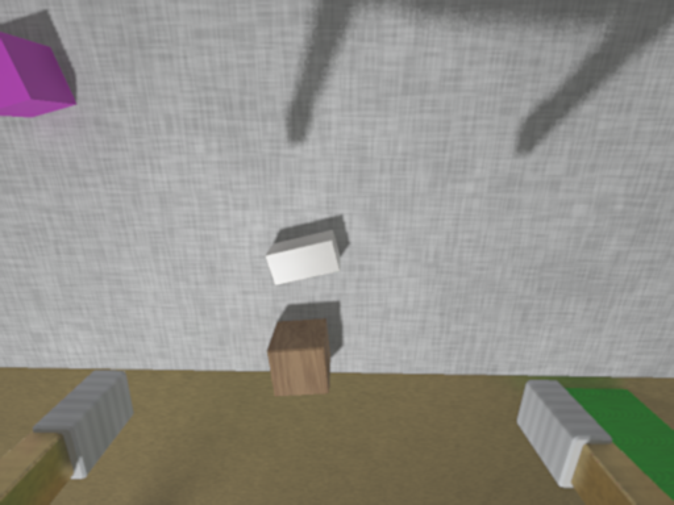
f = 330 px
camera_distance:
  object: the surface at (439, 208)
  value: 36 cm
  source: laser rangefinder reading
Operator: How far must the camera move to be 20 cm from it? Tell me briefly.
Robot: That would be 16 cm.
